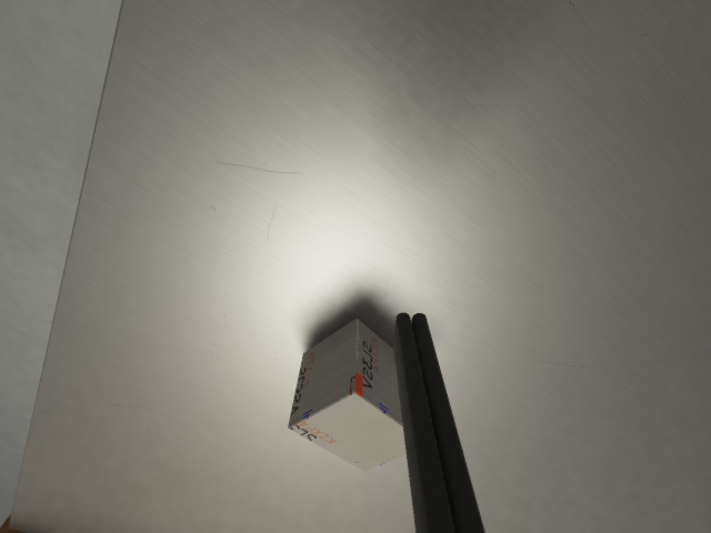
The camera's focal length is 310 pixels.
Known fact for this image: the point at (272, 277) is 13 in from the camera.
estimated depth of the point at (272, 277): 13 in
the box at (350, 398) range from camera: 11.1 in
